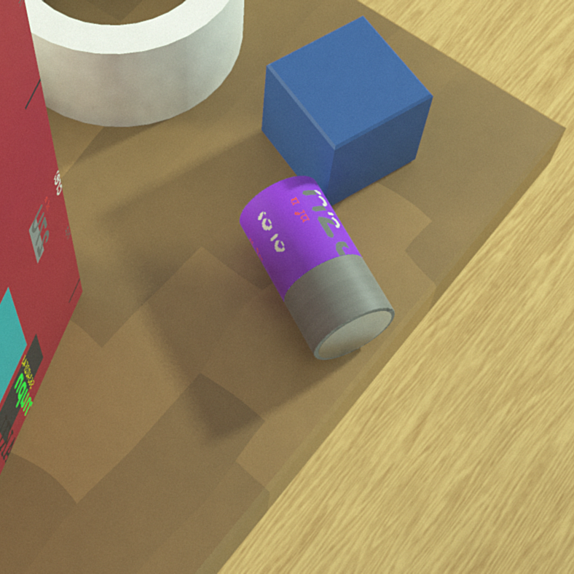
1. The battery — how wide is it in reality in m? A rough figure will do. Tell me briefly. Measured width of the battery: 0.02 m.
The stated value is 0.02 m.
